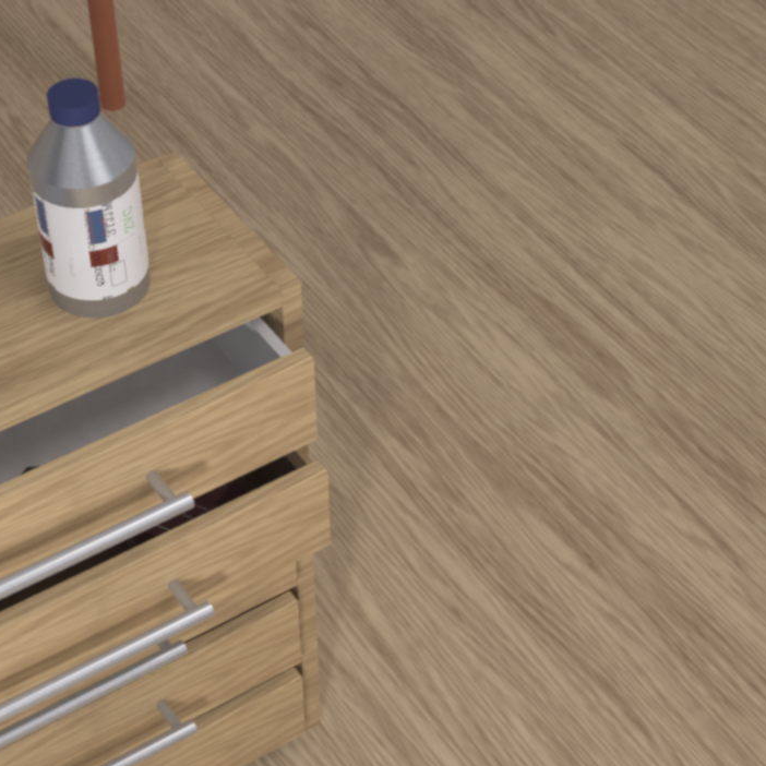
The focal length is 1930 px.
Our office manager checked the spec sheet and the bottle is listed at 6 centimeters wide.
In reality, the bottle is 6 centimeters wide.
